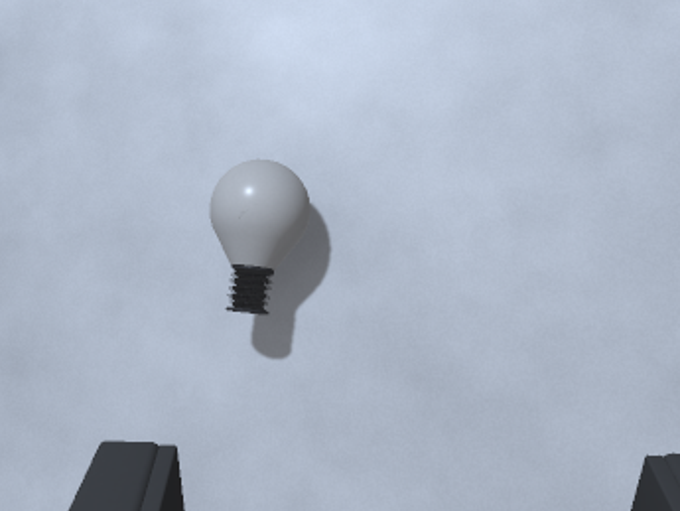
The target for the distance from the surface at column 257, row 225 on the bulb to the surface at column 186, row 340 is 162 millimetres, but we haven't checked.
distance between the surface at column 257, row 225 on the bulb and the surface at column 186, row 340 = 56 millimetres
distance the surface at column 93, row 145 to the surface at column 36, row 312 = 64 millimetres
